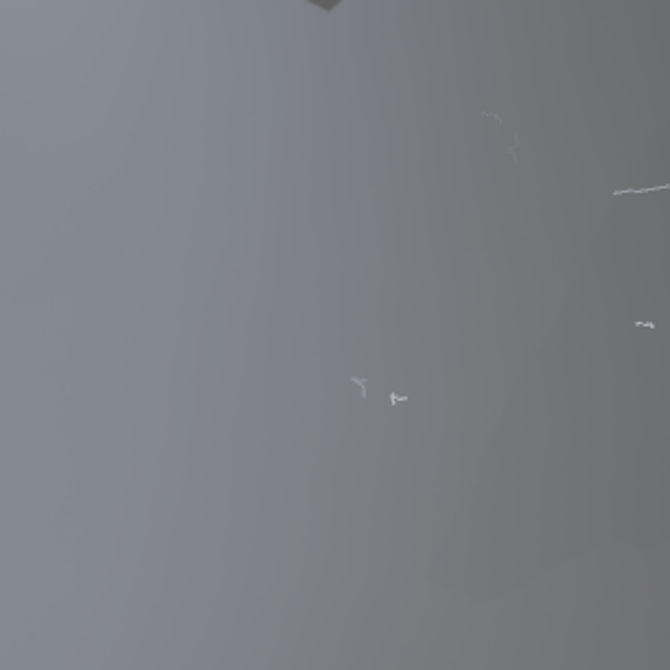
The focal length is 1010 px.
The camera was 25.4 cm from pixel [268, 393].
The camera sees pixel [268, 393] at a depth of 25.4 cm.
